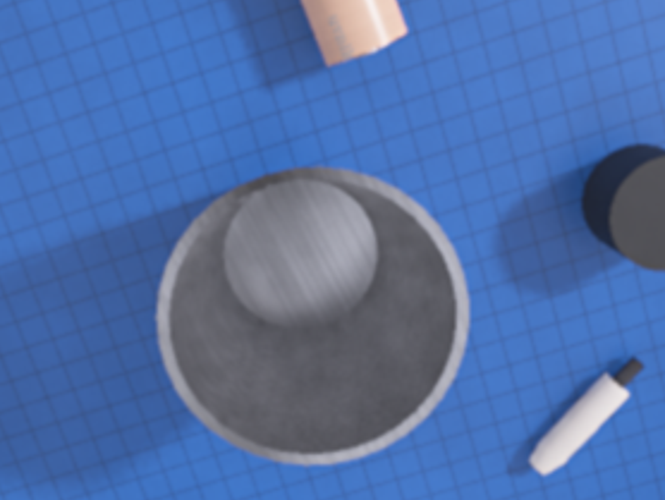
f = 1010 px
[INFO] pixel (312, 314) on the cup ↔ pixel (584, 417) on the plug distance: 100 mm
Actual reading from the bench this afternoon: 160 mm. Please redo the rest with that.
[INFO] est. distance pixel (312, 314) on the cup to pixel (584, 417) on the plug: 160 mm
